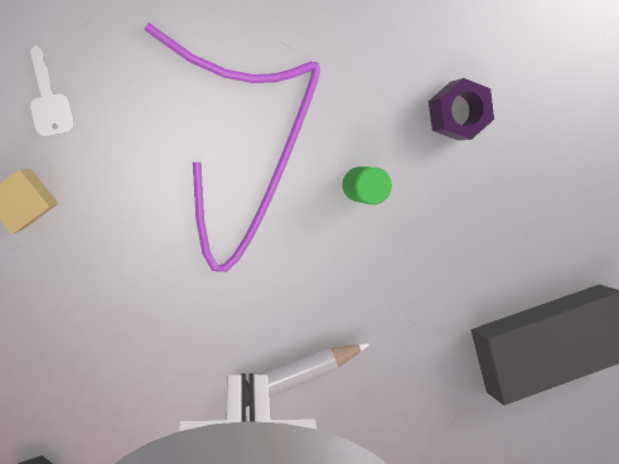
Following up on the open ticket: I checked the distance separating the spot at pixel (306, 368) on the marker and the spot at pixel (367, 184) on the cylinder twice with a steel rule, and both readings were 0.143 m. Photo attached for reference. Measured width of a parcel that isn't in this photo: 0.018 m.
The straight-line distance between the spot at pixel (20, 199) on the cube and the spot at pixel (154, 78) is 0.123 m.
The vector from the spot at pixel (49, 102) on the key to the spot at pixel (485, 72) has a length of 0.32 m.
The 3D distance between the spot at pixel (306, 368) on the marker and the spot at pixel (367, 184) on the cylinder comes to 0.143 m.
